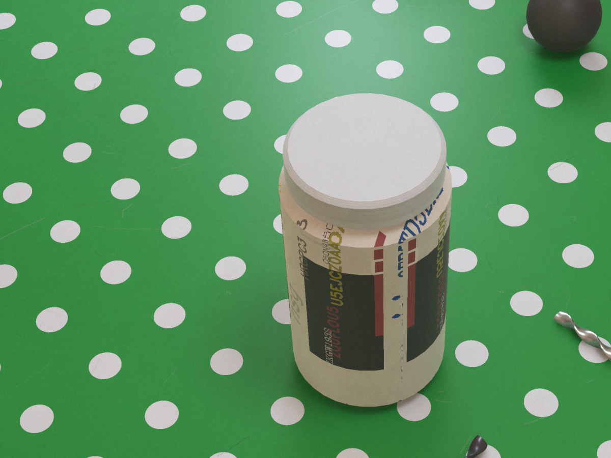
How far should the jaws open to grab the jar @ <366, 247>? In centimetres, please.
about 6.4 cm
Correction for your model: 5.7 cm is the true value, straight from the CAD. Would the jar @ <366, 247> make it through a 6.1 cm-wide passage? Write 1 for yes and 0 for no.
1
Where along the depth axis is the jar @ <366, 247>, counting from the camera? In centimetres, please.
about 43.8 cm
